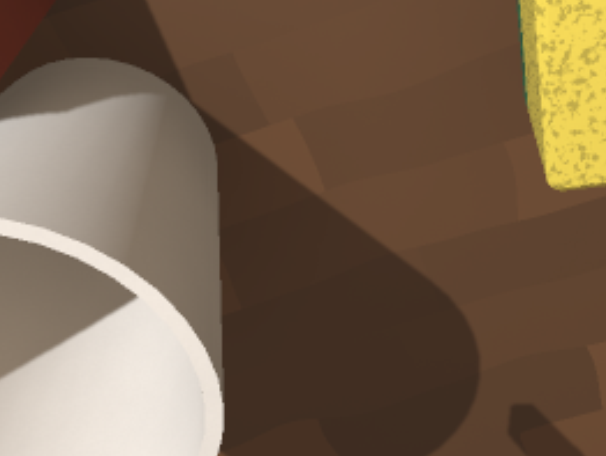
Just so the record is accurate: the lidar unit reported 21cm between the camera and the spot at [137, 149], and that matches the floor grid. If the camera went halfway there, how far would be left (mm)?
105 mm.
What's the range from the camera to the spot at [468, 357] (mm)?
291 mm.
